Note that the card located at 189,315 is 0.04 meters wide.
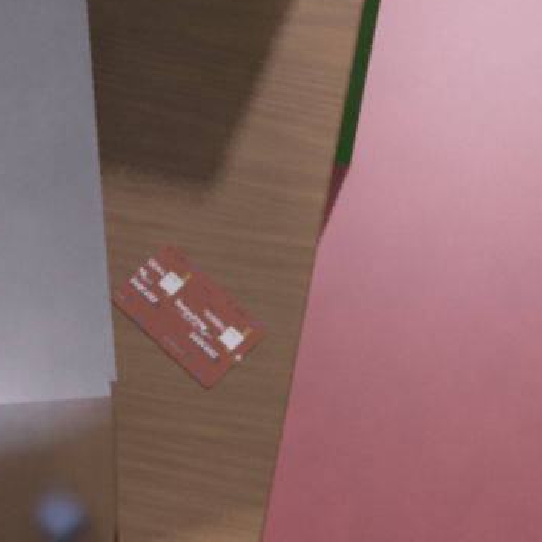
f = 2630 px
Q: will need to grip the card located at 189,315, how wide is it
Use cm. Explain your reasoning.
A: Real size ≈ 4.0 cm (from the question)
There's nothing to calculate: the width is 4.0 cm.
